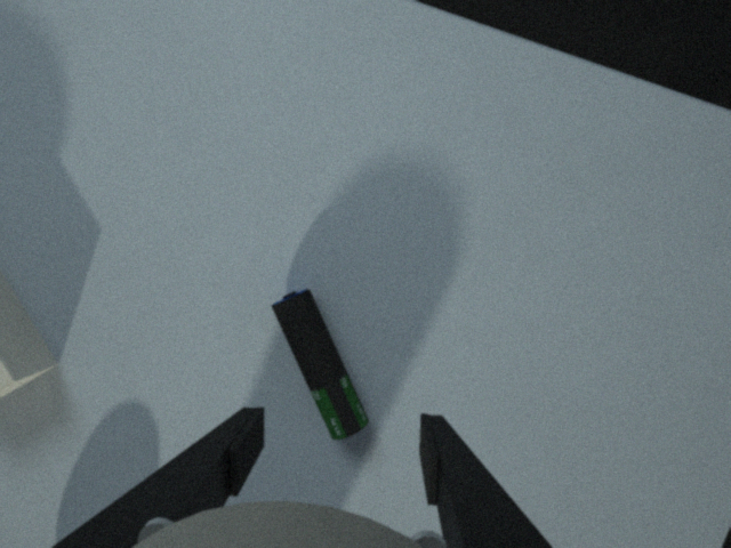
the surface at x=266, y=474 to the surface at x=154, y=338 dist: 8 centimetres
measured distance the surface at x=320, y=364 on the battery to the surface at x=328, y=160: 9 centimetres
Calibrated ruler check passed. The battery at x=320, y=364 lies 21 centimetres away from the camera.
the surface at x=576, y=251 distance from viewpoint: 22 centimetres
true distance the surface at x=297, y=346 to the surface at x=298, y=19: 14 centimetres
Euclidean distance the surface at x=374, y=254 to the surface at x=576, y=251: 9 centimetres
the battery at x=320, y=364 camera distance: 21 centimetres
